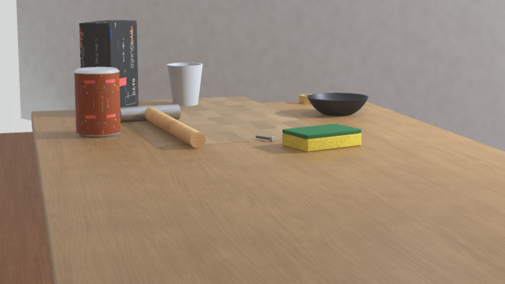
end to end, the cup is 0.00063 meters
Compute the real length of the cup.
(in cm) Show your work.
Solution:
0.00063 meters can't be right, so I'll go by the picture.
Distance from the camera ≈ 193.4 cm
Edge pixels: (184, 62), (184, 105)
Span in the image = 105 − 62 = 43 px
Focal length ≈ 970 px
True span = distance from the camera × span in the image ÷ focal length = 193.4 × 43 ÷ 970 = 8.6 cm
